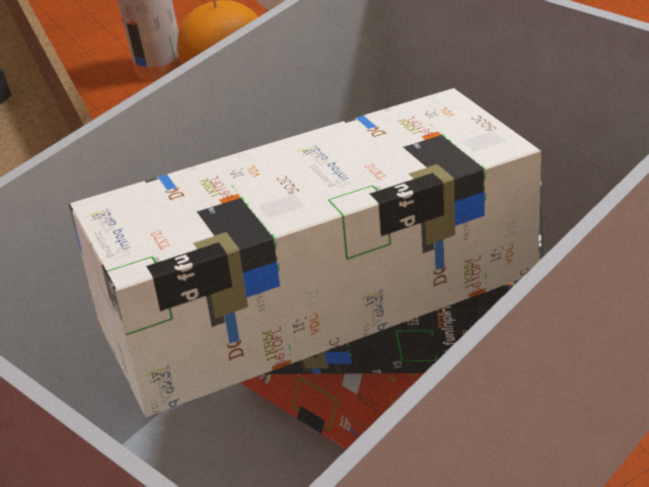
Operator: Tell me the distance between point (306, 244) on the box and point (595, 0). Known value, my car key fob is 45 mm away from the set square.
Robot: around 685 mm
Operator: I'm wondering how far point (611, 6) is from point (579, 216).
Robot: around 415 mm
